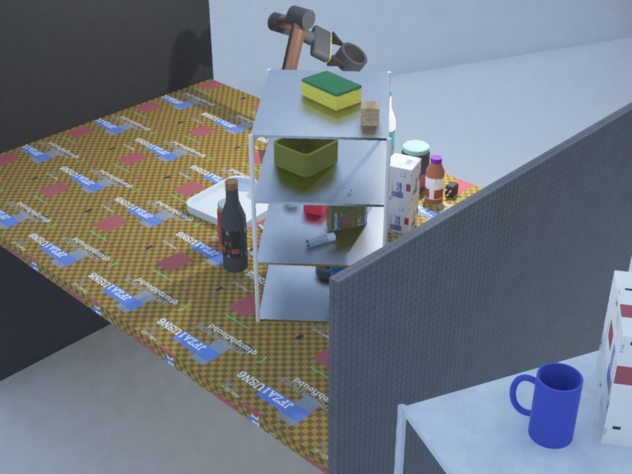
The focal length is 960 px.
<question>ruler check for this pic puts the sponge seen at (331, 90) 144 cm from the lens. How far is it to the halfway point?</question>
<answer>72 cm</answer>
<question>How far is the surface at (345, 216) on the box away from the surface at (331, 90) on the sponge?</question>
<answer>22 cm</answer>
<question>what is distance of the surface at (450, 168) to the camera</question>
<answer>324 cm</answer>
